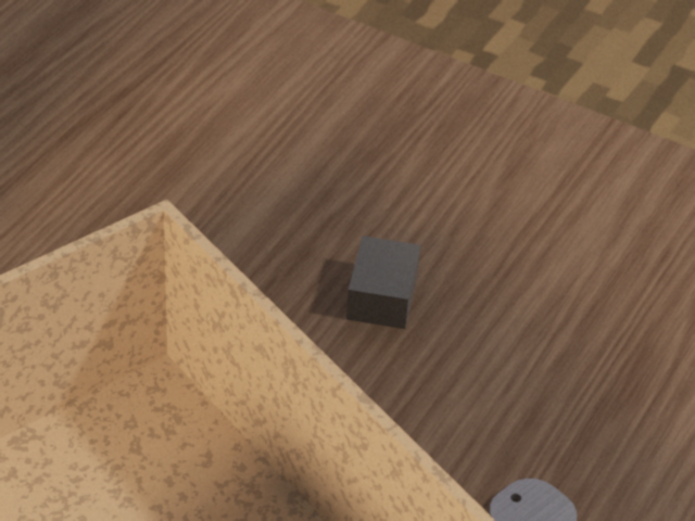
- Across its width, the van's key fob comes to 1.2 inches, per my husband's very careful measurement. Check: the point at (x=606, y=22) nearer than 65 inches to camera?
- no
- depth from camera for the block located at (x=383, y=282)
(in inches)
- Around 28.3 inches.
